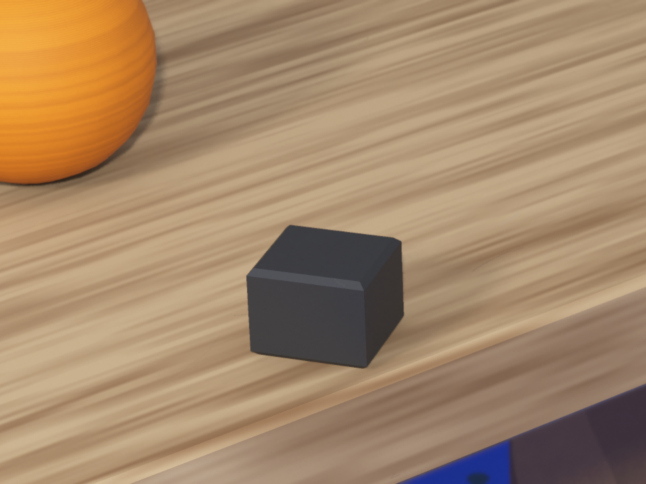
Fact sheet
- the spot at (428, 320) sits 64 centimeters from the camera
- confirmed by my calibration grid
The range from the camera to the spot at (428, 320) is 64 centimeters.
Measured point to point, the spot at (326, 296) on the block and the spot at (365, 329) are 1 centimeter apart.
